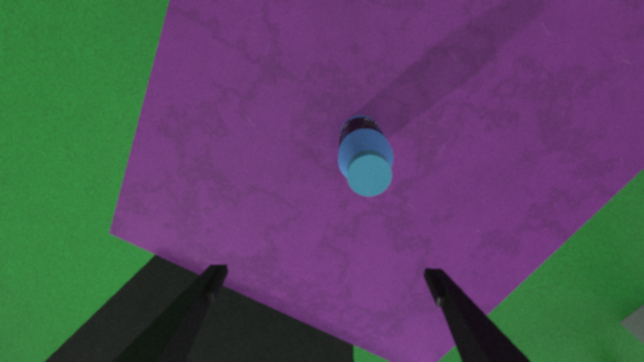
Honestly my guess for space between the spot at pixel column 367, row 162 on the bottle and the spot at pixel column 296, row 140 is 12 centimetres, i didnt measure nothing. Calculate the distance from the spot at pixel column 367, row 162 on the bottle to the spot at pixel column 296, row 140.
14.9 centimetres

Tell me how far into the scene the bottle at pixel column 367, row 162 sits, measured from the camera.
18.5 centimetres

